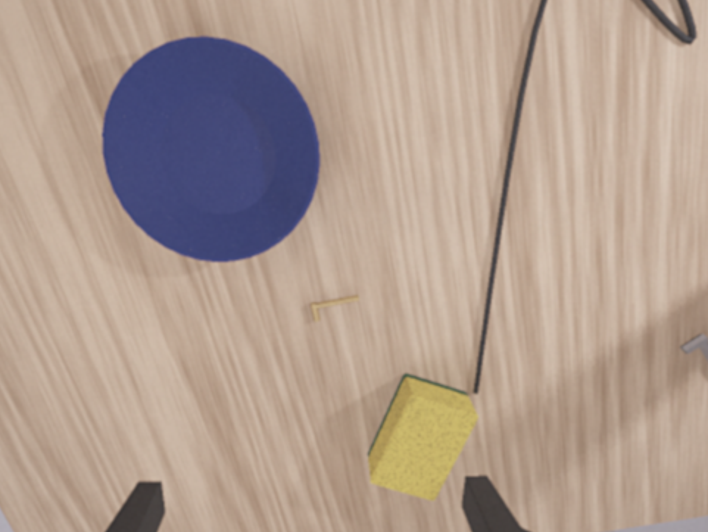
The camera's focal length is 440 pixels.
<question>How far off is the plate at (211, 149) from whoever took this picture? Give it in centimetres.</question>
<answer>34</answer>
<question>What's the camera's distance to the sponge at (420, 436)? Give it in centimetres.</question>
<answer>38</answer>
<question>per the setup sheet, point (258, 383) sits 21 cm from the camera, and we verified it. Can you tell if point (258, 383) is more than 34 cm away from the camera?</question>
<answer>Nope.</answer>
